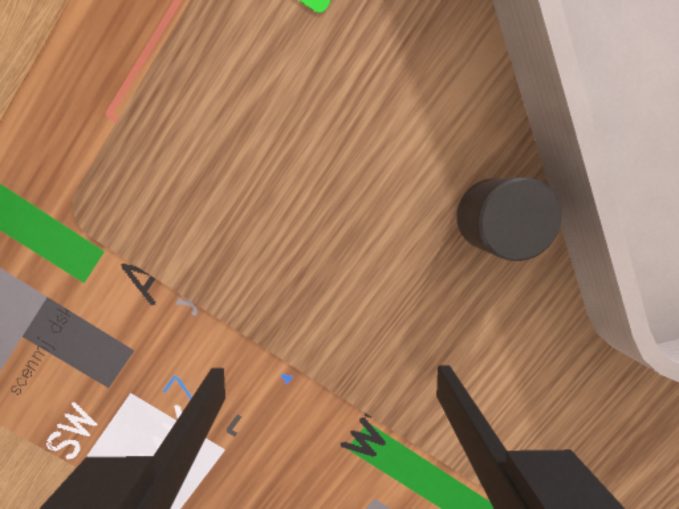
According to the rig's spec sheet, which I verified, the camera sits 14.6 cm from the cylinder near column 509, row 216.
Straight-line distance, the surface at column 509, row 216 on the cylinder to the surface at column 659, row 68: 9.5 cm.
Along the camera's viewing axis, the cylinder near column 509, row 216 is 14.6 cm out.
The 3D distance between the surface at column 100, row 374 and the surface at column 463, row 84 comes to 20.9 cm.
